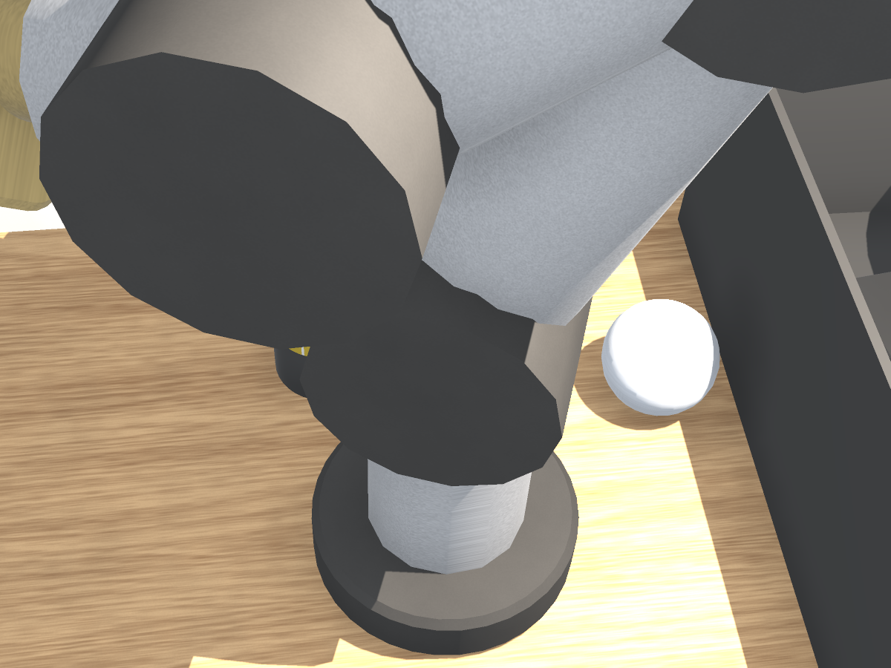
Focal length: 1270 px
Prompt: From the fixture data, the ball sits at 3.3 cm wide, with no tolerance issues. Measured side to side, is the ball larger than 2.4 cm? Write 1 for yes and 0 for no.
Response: 1

